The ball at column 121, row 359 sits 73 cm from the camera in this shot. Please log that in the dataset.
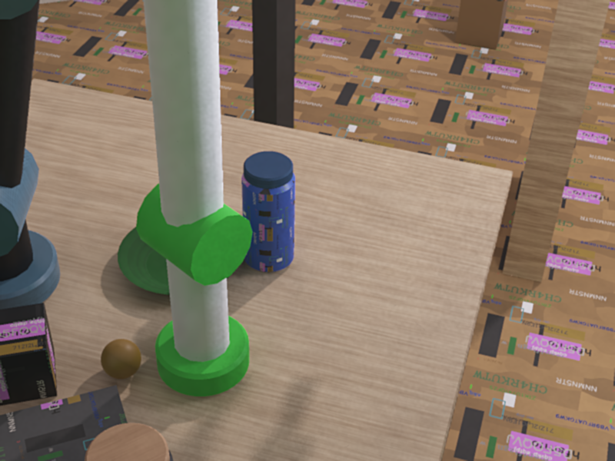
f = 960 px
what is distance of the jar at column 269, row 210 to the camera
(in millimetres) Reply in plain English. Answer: The depth of the jar at column 269, row 210 is 797 millimeters.
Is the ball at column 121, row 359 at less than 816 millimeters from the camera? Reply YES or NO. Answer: YES.
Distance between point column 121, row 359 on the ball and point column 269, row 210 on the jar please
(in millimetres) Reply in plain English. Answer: The 3D distance between point column 121, row 359 on the ball and point column 269, row 210 on the jar comes to 173 millimeters.
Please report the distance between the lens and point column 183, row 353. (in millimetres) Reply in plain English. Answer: Measured from the camera, point column 183, row 353 is 732 millimeters away.
